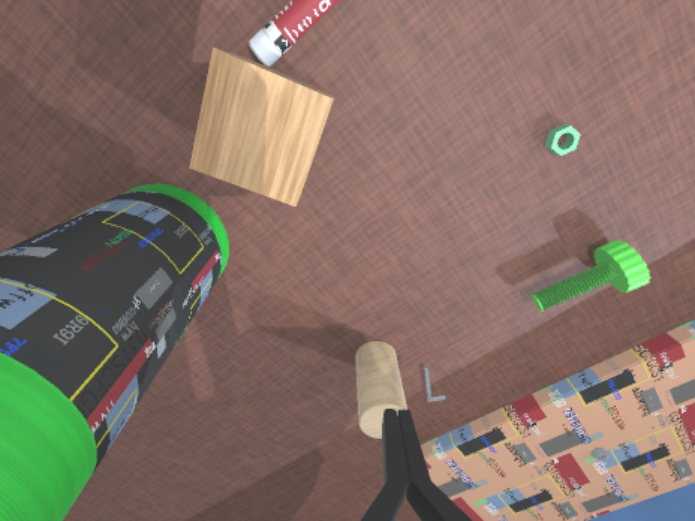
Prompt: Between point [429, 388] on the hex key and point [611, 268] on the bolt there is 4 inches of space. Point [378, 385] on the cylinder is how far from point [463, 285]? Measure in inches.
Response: It comes to 2.3 inches.

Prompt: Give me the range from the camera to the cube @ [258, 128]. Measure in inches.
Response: The camera is 3.9 inches from the cube @ [258, 128].

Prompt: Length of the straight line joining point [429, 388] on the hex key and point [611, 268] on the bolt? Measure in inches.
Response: I get 4 inches.

